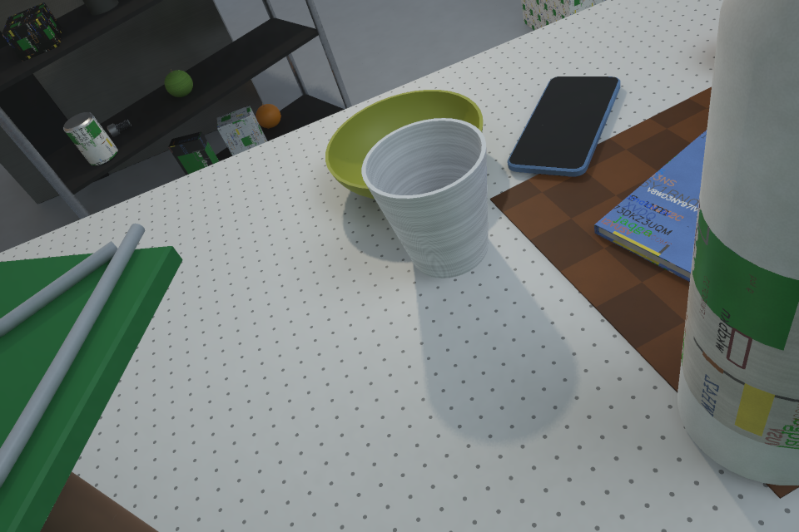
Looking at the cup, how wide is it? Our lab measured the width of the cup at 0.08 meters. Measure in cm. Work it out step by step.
Actual size = 8.0 cm (given)
Answer: 8.0 cm
